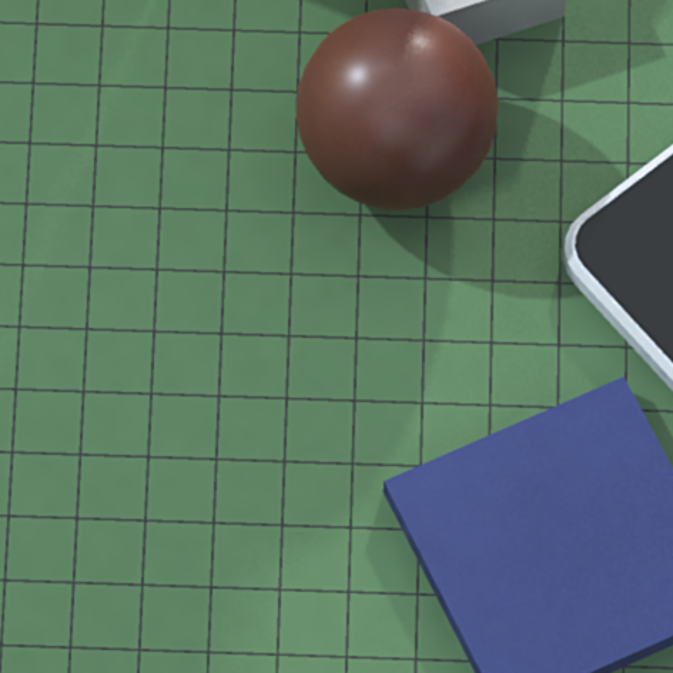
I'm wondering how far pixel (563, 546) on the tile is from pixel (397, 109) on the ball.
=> Measured in 3D, the distance from pixel (397, 109) on the ball to pixel (563, 546) on the tile is 9.7 cm.
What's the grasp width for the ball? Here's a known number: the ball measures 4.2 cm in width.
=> The width across the ball works out to 4.2 cm.
